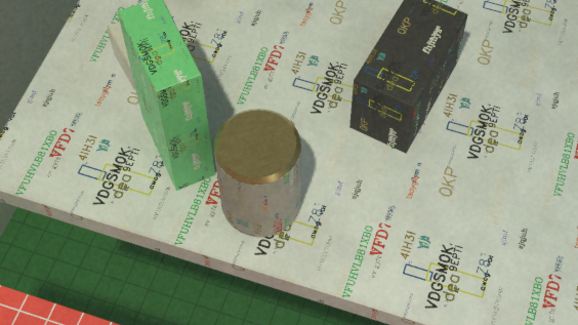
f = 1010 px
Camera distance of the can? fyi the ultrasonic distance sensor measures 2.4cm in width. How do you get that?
Real size ~ 7.1 cm
Opposite edges: (217, 172), (300, 172)
Size in pixels = 300 - 217 = 83 px
Depth = focal length * real size / size in pixels = 1010 * 7.1 / 83 = 86.4 cm
